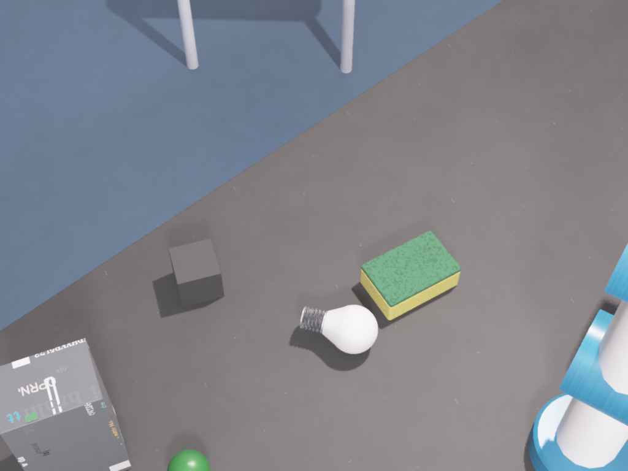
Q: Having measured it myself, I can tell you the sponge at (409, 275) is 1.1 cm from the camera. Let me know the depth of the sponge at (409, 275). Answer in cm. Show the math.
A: 1.1 cm can't be right, so I'll go by the picture.
True size ≈ 6.9 cm
Endpoints: (396, 247), (424, 301)
Size in the image = √((424 - 396)² + (301 - 247)²) = 61 px
Focal length ≈ 960 px
Depth = focal length · true size / size in the image = 960 · 6.9 / 61 = 108.6 cm
